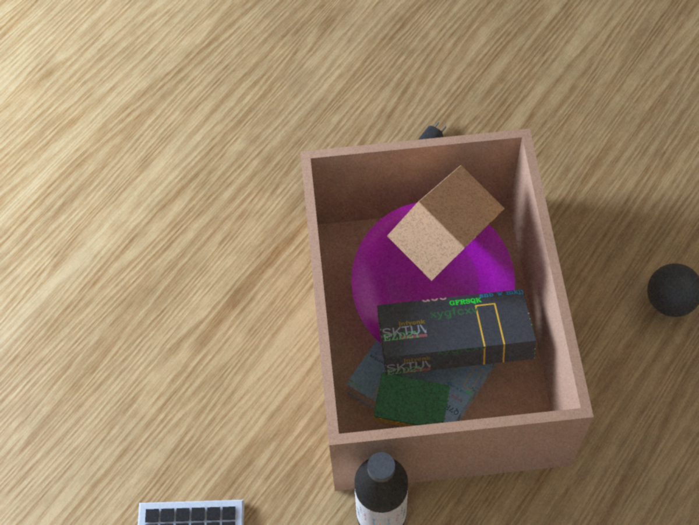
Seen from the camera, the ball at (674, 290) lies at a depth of 1.44 m.
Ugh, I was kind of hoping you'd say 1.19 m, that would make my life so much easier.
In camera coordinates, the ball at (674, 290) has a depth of 1.44 m.
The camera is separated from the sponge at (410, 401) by 1.37 m.
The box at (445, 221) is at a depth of 1.34 m.
